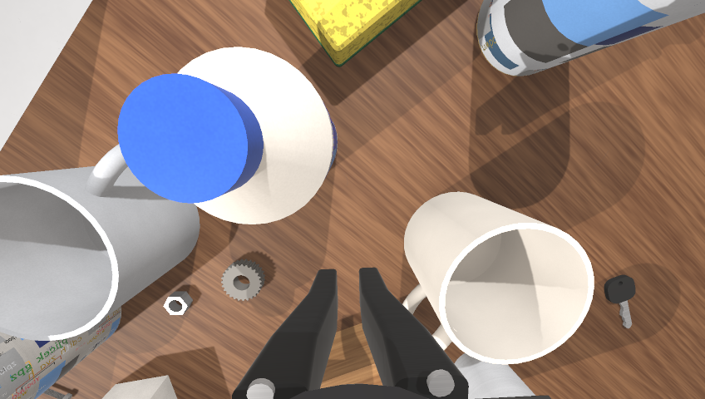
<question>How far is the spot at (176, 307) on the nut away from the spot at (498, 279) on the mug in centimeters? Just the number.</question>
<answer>25.5</answer>
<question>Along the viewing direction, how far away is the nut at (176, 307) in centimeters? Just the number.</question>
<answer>21.8</answer>
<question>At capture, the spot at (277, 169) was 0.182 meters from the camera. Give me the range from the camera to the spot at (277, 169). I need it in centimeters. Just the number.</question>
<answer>18.2</answer>
